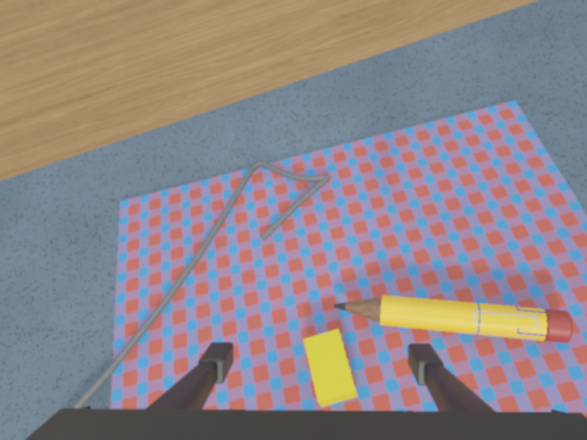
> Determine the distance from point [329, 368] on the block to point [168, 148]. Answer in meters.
0.196 m
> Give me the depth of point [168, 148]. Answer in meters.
0.333 m
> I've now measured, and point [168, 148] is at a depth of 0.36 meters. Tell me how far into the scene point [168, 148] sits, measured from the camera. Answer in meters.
0.36 m
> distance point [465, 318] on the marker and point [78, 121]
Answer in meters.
1.504 m
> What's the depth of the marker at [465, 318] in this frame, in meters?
0.23 m
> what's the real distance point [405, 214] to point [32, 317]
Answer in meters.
0.242 m
